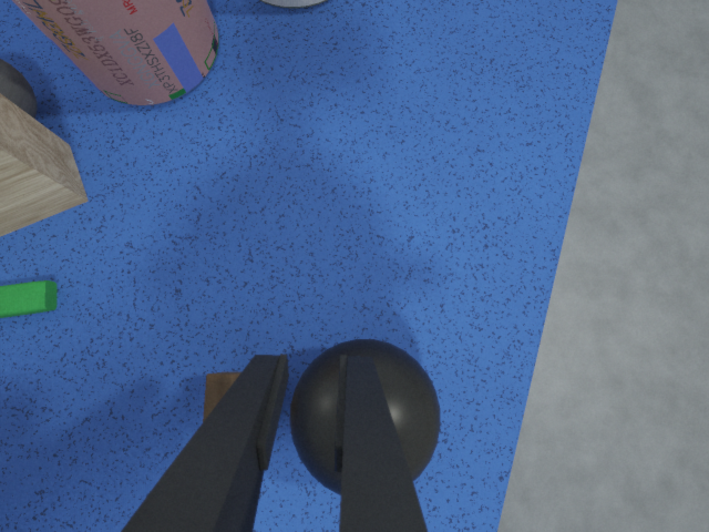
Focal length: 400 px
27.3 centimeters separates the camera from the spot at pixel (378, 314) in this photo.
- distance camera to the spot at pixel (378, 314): 27.3 centimeters
